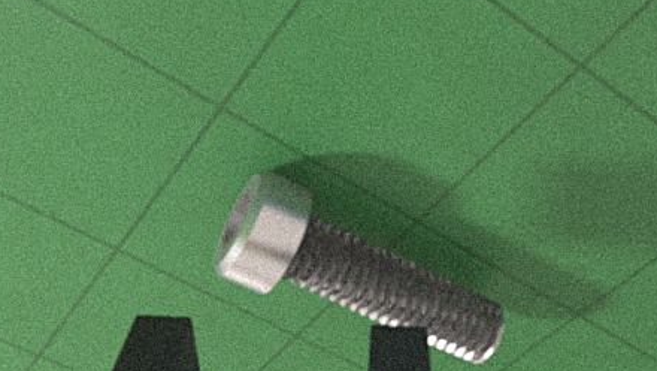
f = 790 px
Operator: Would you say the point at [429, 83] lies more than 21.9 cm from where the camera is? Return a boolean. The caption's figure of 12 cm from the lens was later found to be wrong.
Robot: false
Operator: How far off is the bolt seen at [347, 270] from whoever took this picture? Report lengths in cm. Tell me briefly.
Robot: Around 16.9 cm.
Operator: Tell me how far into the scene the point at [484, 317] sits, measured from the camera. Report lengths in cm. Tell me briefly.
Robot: That's 18 cm.
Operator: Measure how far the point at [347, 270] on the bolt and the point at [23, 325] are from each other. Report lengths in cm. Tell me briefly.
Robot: ~10.1 cm
